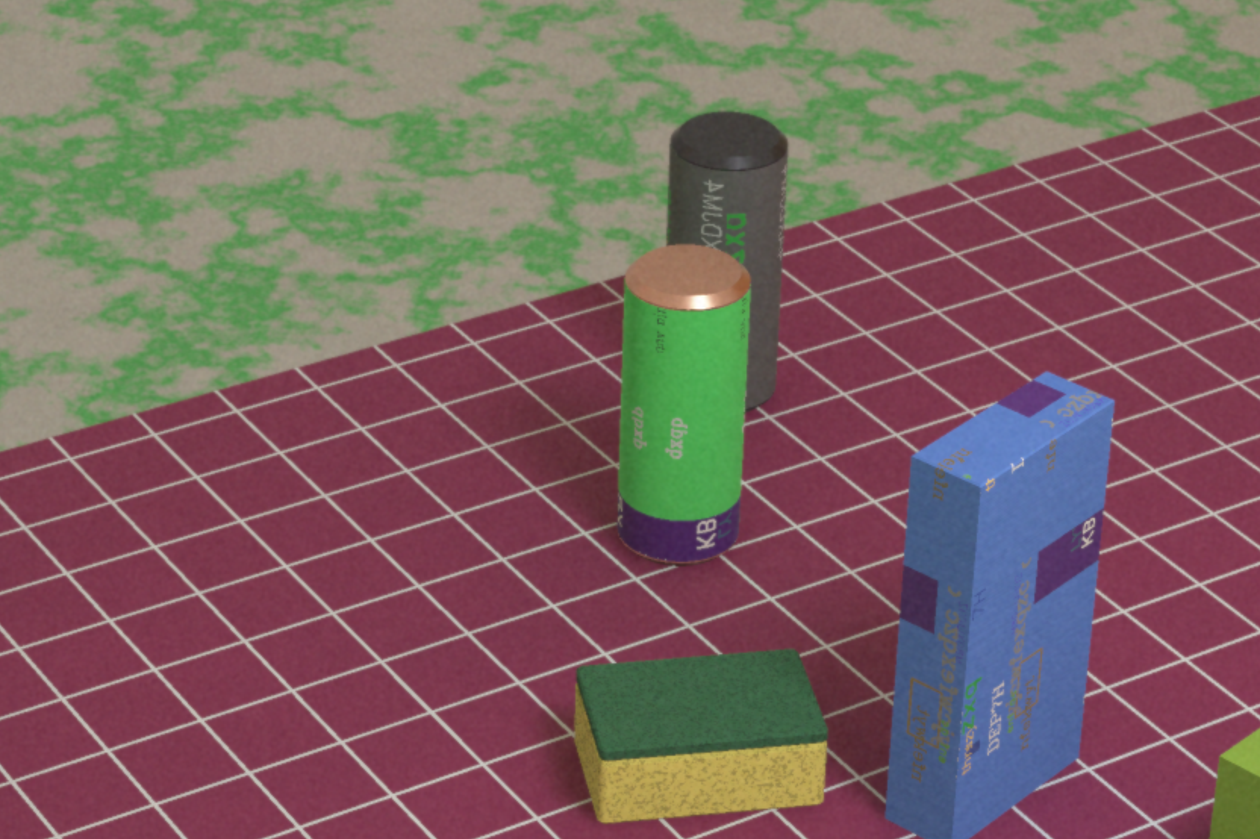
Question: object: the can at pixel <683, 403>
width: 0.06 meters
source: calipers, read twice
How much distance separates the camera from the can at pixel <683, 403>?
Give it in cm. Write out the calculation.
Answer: Physical span = 6.0 cm (from the question)
Edge pixels: (621, 403), (743, 407)
Apparent span = √((743 − 621)² + (407 − 403)²) = 122 px
Focal length ≈ 4110 px
Depth = focal length × physical span / apparent span = 4110 × 6.0 / 122 = 202.1 cm
